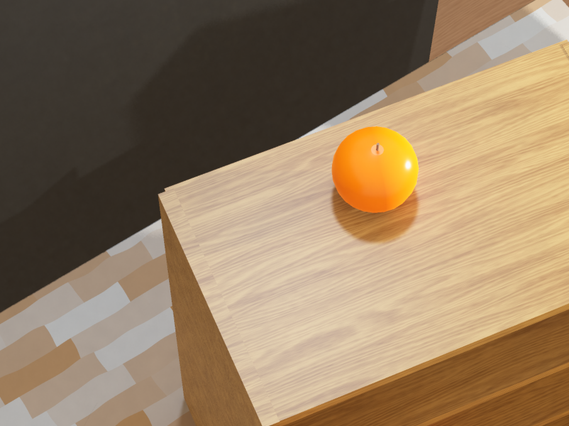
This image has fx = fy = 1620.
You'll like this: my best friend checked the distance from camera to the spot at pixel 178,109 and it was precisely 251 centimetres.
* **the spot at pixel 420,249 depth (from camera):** 156 centimetres.
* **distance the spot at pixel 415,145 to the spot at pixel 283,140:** 121 centimetres.
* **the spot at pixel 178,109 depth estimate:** 251 centimetres.
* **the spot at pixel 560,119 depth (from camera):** 163 centimetres.
